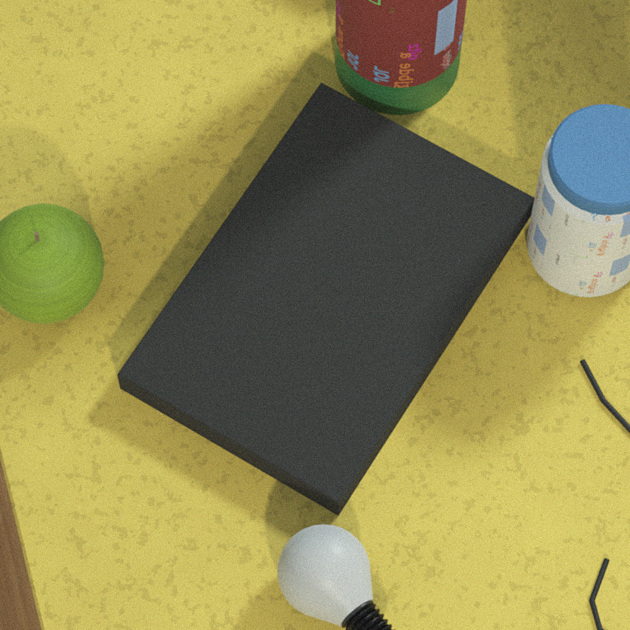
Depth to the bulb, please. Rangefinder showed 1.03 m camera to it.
1.03 m
